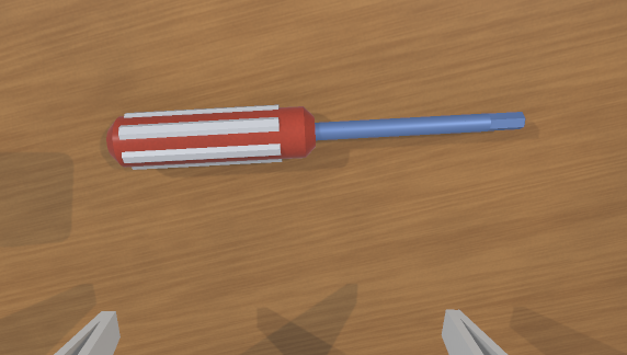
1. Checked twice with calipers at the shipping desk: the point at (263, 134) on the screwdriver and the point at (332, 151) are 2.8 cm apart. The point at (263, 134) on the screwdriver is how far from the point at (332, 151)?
2.8 cm
